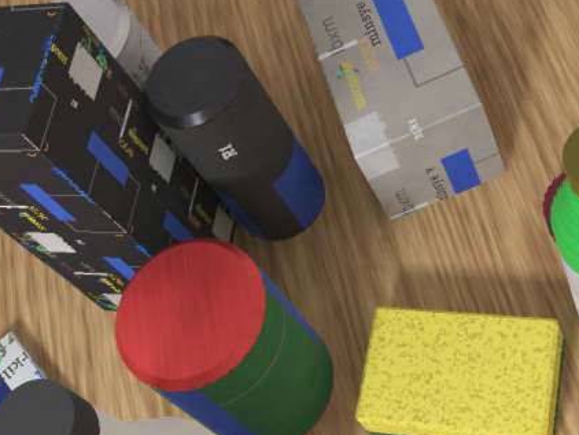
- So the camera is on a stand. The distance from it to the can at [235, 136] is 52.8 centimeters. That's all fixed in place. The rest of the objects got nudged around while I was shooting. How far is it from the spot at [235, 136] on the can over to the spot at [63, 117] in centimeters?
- Around 9 centimeters.
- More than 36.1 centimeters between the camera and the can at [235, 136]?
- Yes.
